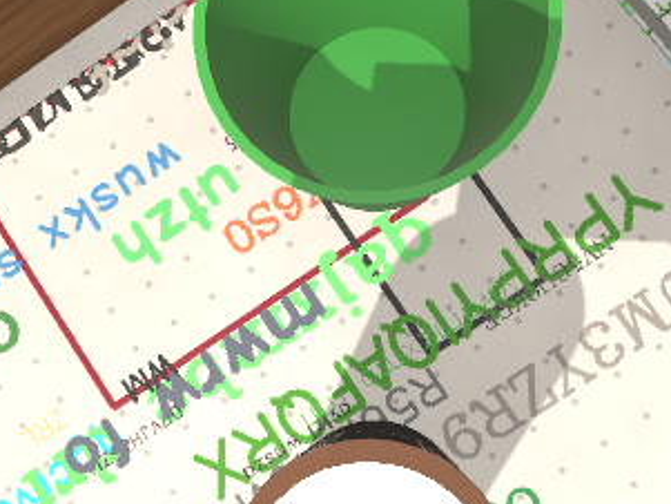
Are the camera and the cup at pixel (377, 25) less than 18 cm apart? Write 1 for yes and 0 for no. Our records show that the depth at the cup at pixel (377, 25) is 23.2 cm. 0.
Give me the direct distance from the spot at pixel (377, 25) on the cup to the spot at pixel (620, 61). 5.5 cm.
